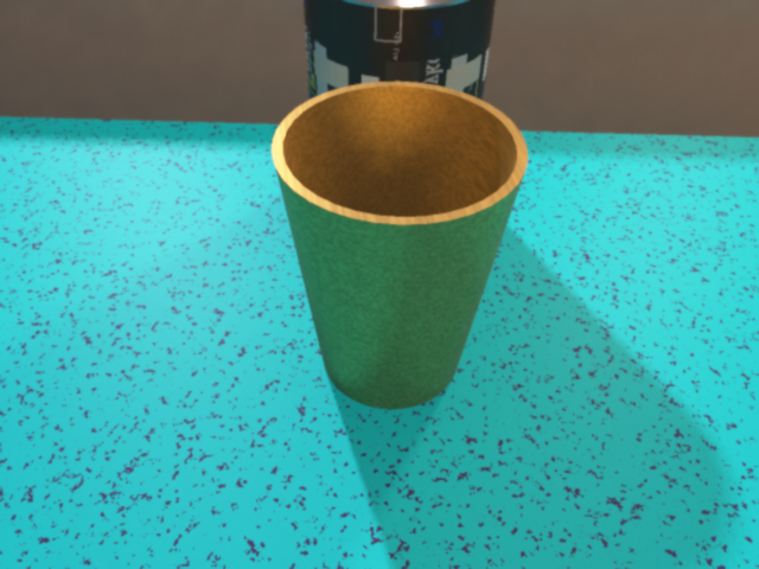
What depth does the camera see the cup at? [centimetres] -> 18.9 centimetres.
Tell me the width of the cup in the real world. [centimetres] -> 6.3 centimetres.
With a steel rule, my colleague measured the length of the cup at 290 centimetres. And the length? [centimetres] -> It looks closer to 10.2 centimetres, so I'd double-check that 290 centimetres.
